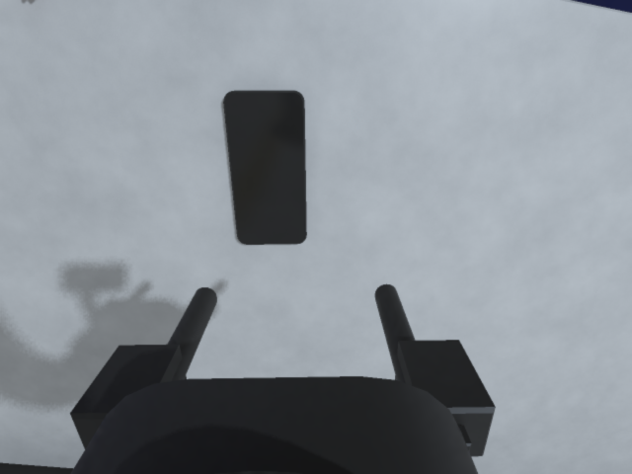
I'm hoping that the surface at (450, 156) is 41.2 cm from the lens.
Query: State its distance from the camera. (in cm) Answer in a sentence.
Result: Its depth is about 37.4 cm.
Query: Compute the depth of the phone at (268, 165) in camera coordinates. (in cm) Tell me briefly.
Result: About 36.5 cm.
